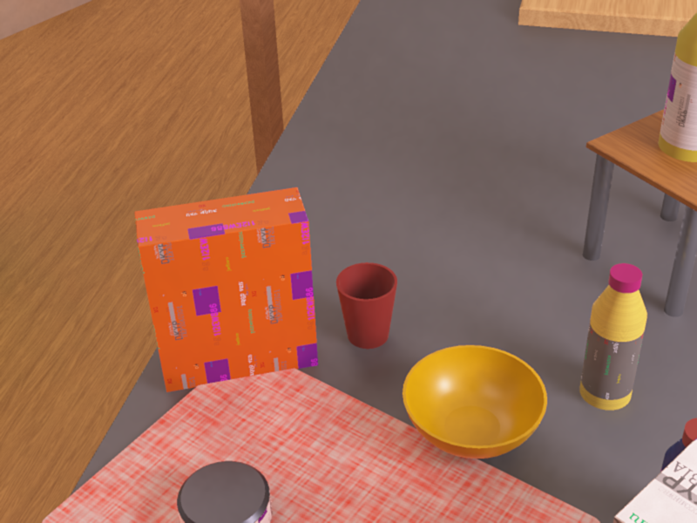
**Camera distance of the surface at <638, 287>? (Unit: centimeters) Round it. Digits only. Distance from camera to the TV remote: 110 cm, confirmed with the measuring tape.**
96

